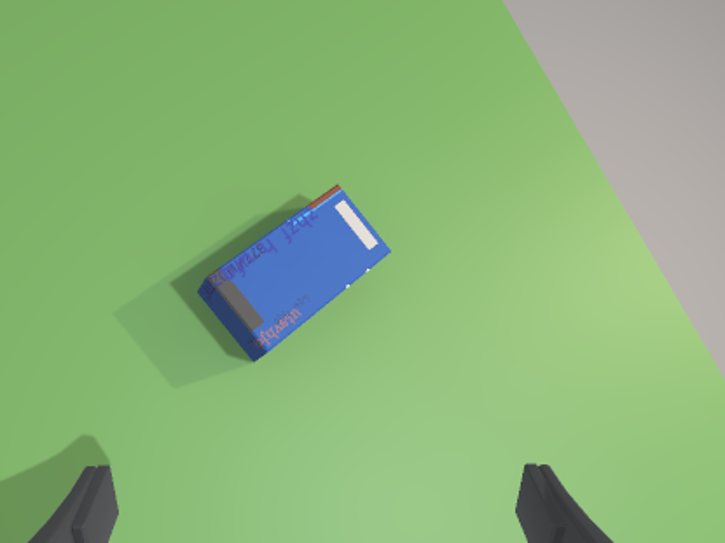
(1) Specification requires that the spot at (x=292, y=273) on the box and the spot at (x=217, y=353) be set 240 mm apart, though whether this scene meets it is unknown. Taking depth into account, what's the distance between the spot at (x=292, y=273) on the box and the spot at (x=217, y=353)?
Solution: In the real scene, the spot at (x=292, y=273) on the box and the spot at (x=217, y=353) are separated by 45 mm, point to point.
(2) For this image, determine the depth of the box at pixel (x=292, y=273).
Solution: The box at pixel (x=292, y=273) sits 245 mm from the camera.
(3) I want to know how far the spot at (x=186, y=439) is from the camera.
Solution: The range from the camera to the spot at (x=186, y=439) is 228 mm.
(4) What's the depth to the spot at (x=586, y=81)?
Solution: The camera is separated from the spot at (x=586, y=81) by 1570 mm.
